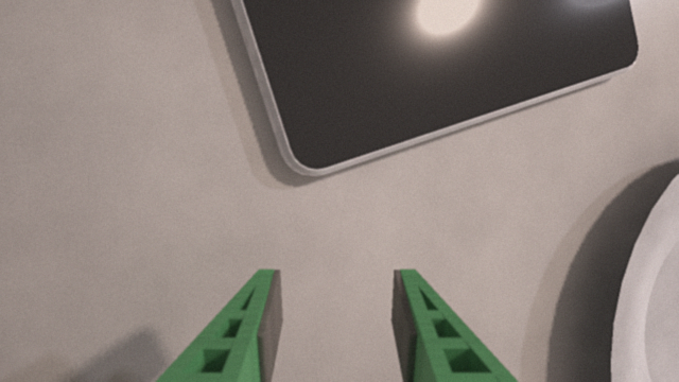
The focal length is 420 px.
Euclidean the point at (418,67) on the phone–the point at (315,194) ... 55mm
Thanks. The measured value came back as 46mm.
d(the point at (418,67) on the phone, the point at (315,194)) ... 46mm
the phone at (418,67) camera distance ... 117mm
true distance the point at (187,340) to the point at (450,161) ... 90mm
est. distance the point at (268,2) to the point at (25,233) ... 78mm
